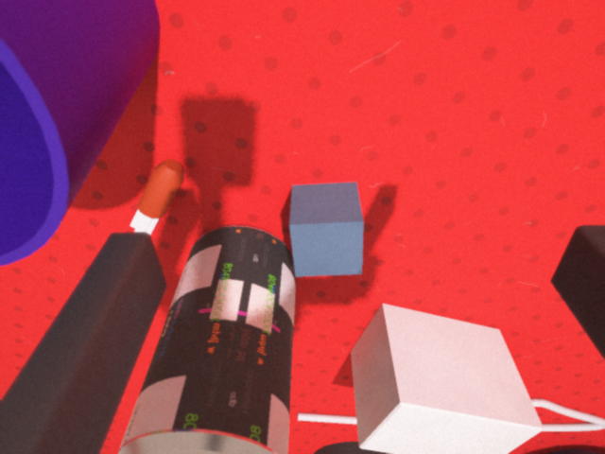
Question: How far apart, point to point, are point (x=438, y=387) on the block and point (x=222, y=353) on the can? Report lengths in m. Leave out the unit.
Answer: 0.137

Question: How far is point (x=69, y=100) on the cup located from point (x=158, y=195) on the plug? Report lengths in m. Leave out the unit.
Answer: 0.119

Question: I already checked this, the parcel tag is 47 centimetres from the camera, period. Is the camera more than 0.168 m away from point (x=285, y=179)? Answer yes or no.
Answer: Yes.

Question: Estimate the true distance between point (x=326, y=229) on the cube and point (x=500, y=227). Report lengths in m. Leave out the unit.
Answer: 0.11

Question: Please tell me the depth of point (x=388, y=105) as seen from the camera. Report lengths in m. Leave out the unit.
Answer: 0.184

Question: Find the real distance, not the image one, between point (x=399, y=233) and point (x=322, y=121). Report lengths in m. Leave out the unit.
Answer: 0.083

